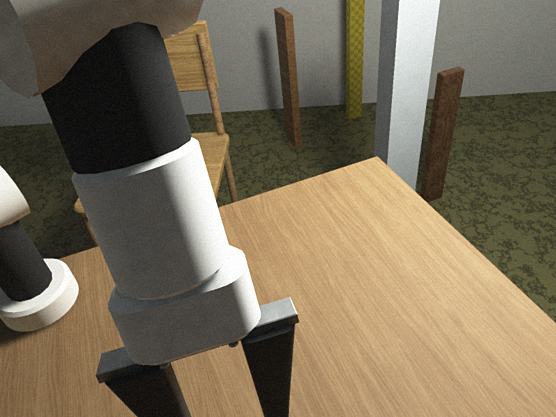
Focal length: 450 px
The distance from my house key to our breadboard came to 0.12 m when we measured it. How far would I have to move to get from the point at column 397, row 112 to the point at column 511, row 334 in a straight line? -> Approx. 0.953 m
